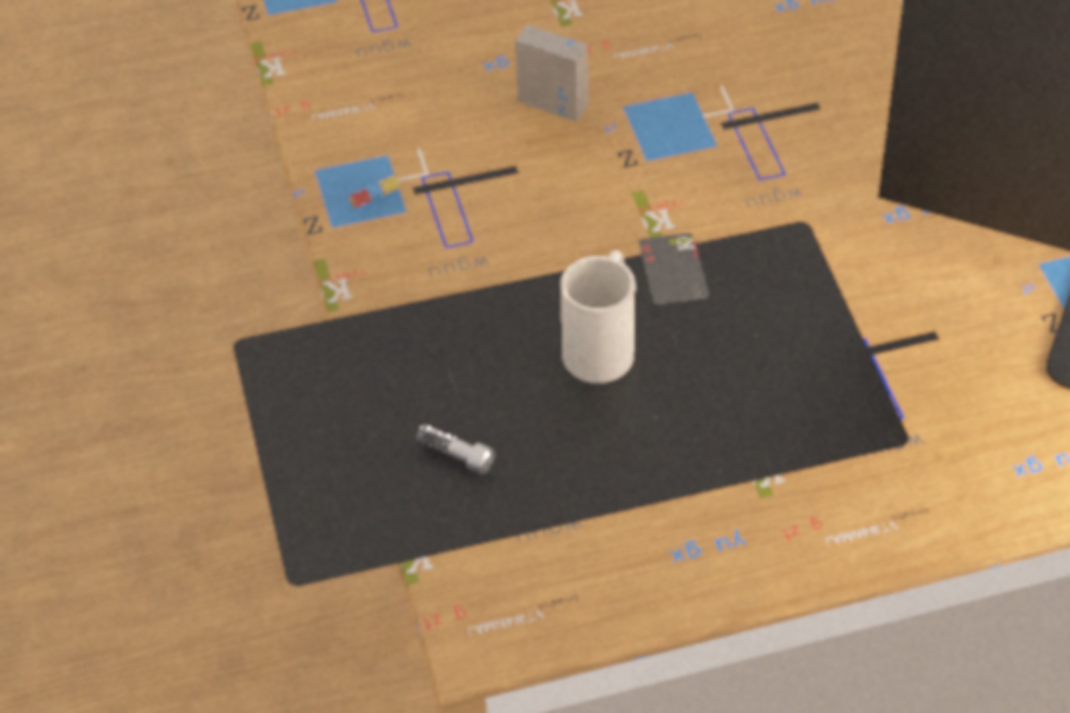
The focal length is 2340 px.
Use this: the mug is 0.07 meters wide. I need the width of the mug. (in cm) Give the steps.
True span: about 7.0 cm (given)
So the width is 7.0 cm.
